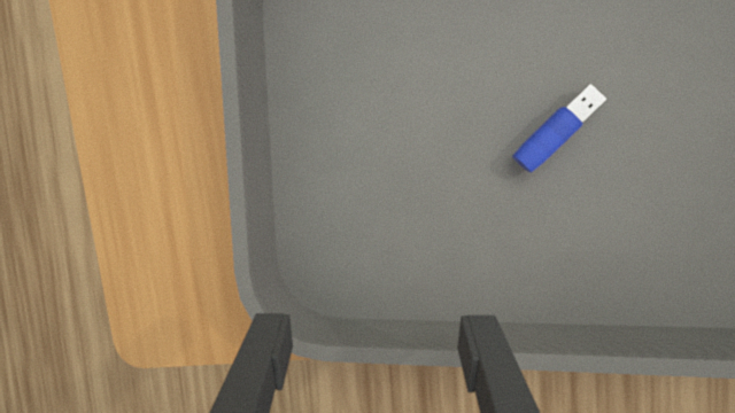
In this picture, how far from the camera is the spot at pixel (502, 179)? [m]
0.175 meters
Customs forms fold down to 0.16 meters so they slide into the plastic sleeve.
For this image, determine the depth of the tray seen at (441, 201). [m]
0.18 meters
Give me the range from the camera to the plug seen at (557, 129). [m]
0.159 meters
